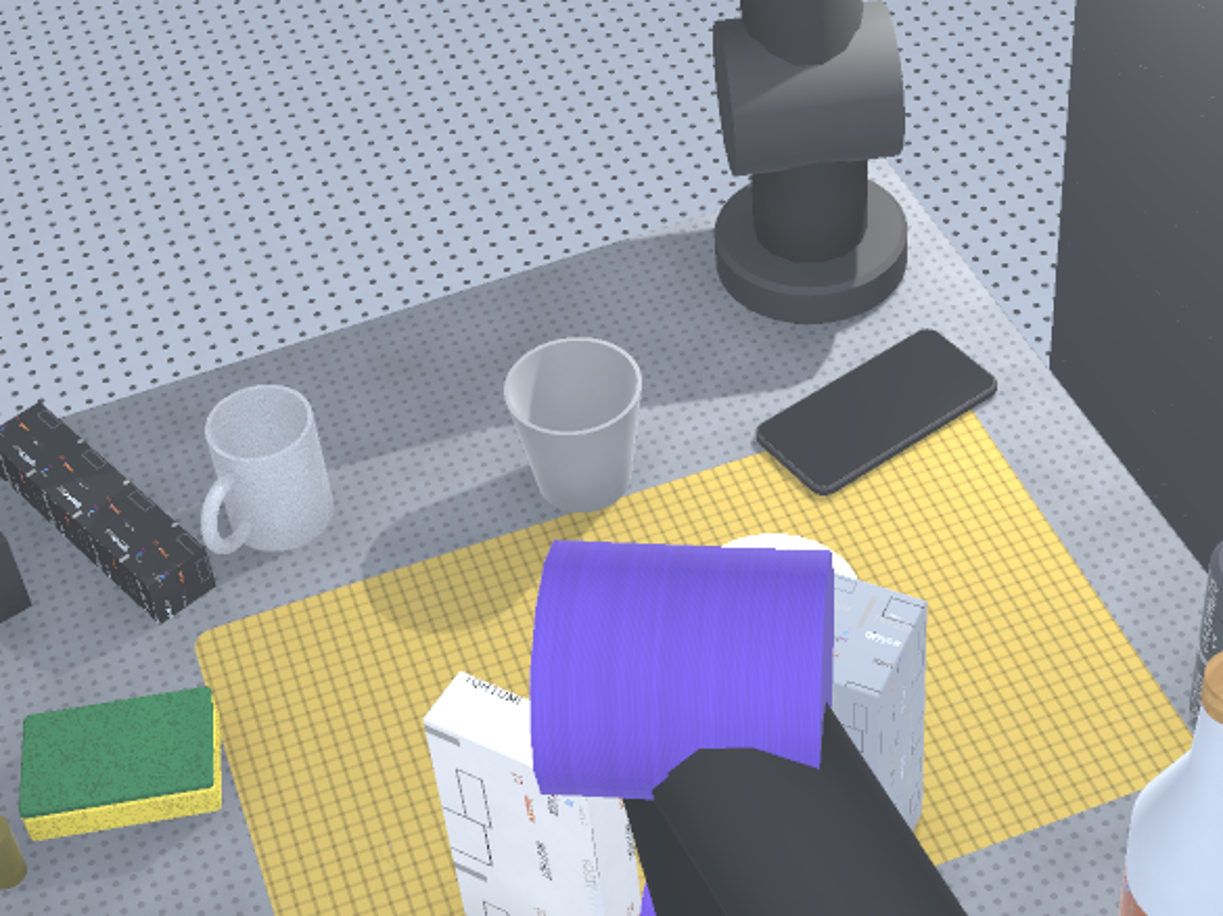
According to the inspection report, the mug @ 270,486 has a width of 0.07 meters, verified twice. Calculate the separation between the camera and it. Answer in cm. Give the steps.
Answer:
True size ≈ 7.0 cm (your figure)
Edge pixels: (216, 469), (325, 469)
Size in the image = 325 - 216 = 109 px
Focal length ≈ 2360 px
Depth = focal length * true size / size in the image = 2360 * 7.0 / 109 = 151.6 cm
